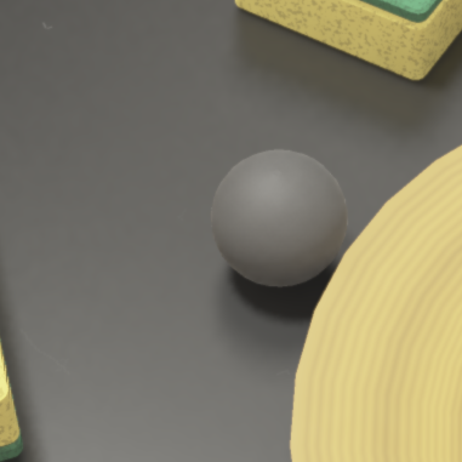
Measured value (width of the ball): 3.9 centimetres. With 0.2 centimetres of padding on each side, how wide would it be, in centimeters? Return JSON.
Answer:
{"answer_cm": 4.3}
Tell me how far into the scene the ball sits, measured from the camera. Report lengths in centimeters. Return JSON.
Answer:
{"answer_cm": 47.4}
